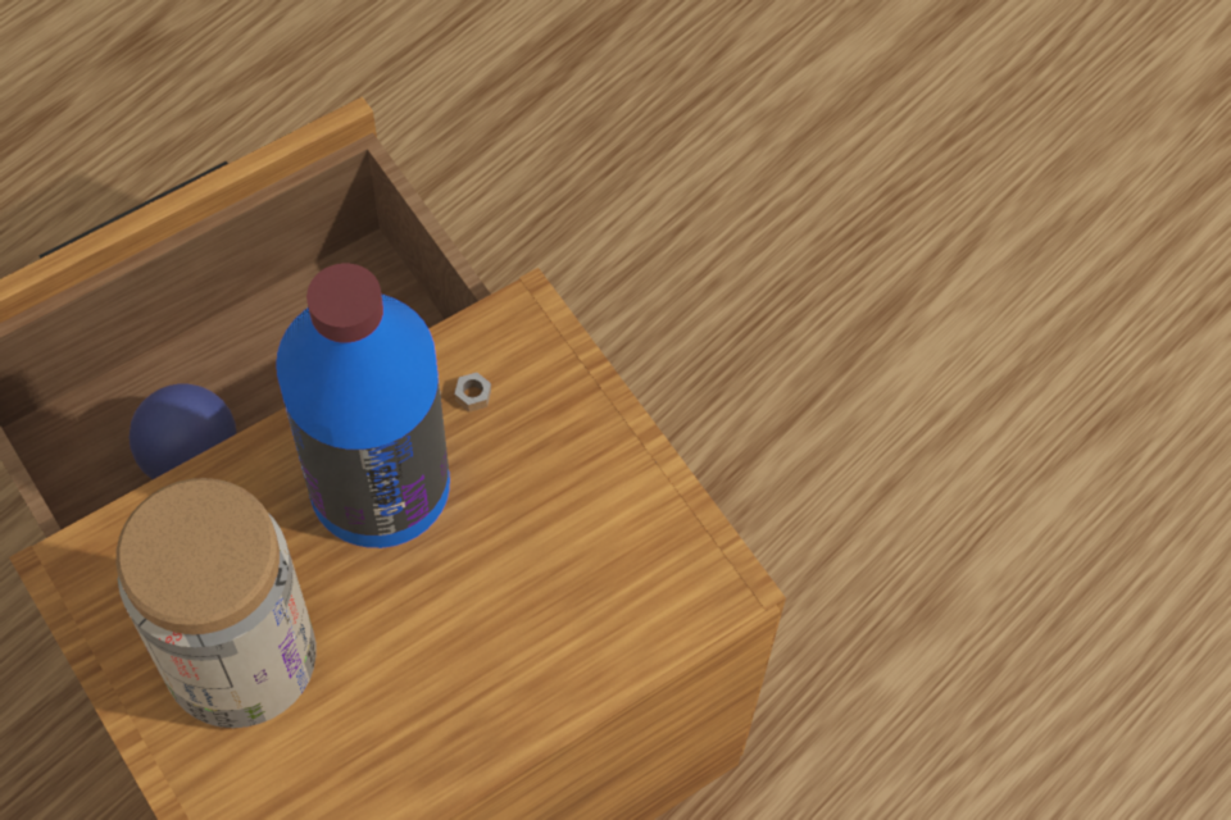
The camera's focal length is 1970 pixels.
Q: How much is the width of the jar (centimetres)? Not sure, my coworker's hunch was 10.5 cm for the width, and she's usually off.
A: 6.7 cm.
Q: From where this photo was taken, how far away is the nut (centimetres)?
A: 96.9 cm.
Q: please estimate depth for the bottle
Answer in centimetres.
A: 82.6 cm.
